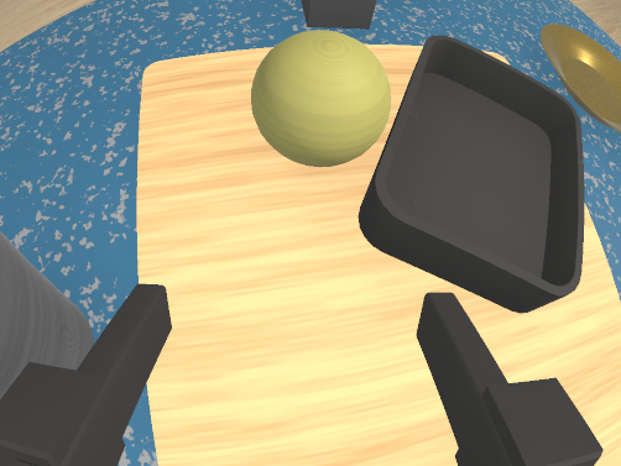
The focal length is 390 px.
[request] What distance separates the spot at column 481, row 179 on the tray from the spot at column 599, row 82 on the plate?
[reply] 22.5 cm
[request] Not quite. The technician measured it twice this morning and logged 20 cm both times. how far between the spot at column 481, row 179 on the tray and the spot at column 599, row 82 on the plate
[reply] 20 cm
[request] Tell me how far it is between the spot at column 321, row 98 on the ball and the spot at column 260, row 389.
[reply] 10.9 cm
